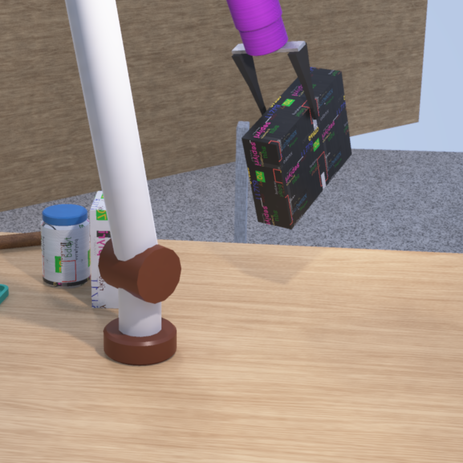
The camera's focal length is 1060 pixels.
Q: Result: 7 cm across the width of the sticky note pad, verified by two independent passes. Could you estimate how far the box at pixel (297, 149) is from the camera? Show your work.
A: Physical size ≈ 22.6 cm
Edges: (253, 199), (343, 87)
Apparent size = √((343 - 253)² + (199 - 87)²) = 144 px
Distance from the camera = focal length · physical size / apparent size = 1060 · 22.6 / 144 = 166.4 cm
